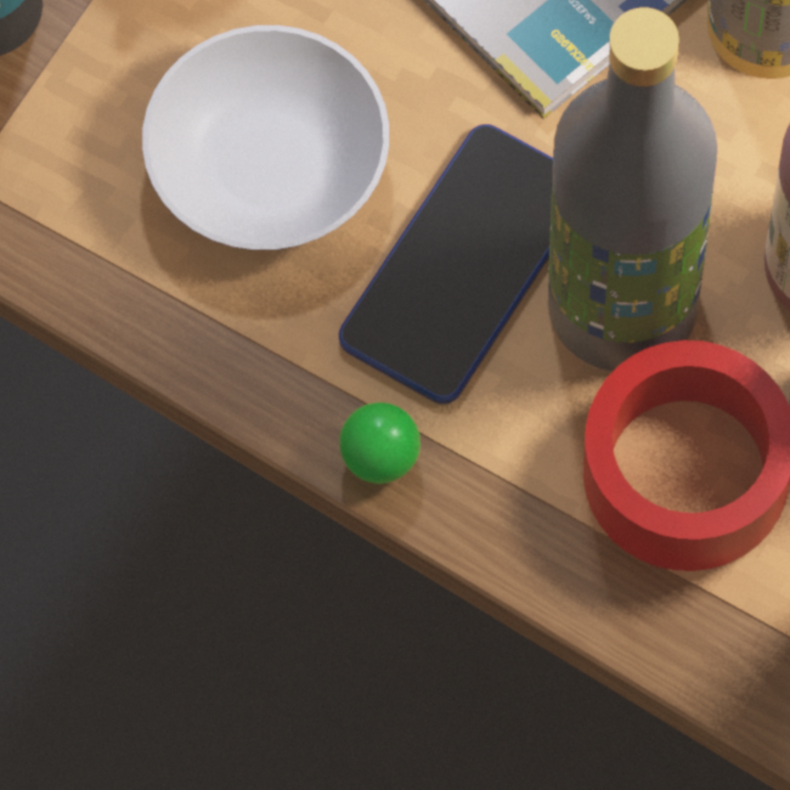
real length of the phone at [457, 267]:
0.14 meters
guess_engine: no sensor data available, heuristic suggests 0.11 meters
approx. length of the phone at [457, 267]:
0.14 meters
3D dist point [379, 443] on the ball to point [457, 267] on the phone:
0.11 meters
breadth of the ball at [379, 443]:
0.04 meters
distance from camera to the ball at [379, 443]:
2 meters
